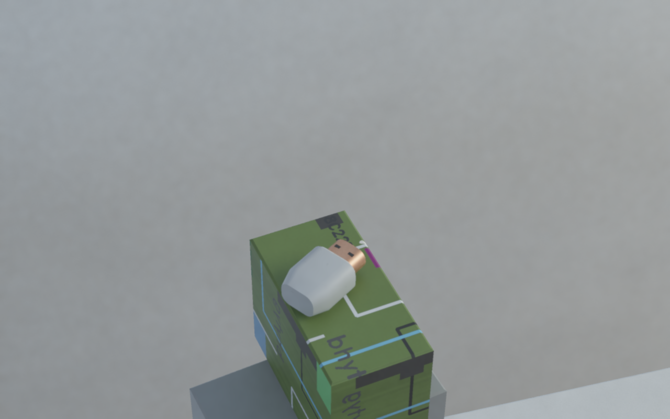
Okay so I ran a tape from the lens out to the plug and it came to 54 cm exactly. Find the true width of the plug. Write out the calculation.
Depth ~ 54.0 cm (your figure)
Edge pixels: (305, 256), (342, 297)
Size in pixels = sqrt((342 - 305)**2 + (297 - 256)**2) = 55 px
Focal length ~ 1400 px
Real size = depth * size in pixels / focal length = 54.0 * 55 / 1400 = 2.1 cm
